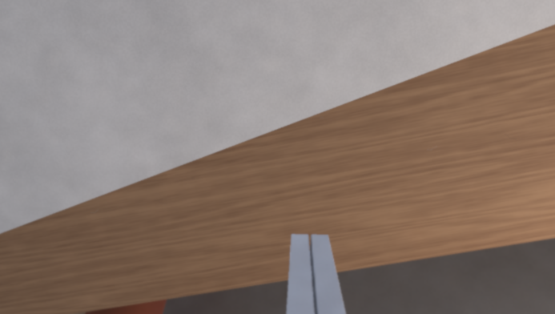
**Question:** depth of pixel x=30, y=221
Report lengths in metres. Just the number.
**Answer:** 0.225

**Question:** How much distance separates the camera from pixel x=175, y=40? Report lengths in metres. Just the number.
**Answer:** 0.172

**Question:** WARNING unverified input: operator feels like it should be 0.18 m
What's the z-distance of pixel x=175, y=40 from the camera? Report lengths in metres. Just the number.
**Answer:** 0.172

